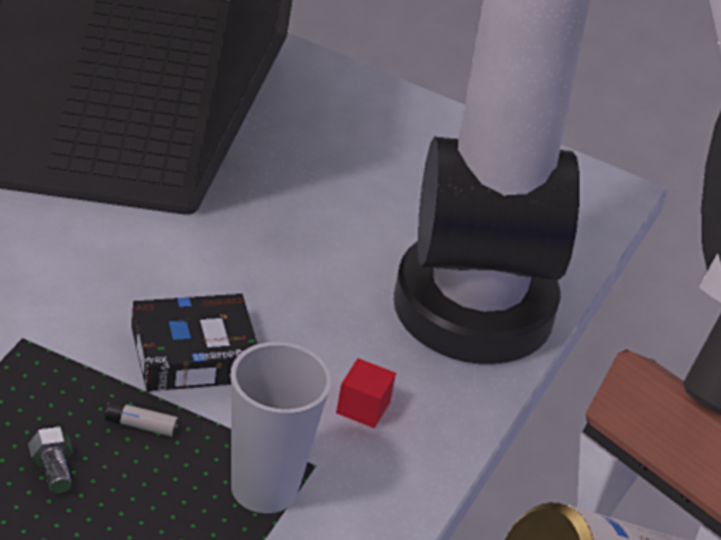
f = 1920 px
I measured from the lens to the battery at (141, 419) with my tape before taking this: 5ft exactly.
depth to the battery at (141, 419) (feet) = 5
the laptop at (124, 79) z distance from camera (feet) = 6
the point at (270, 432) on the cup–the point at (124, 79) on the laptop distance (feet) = 2
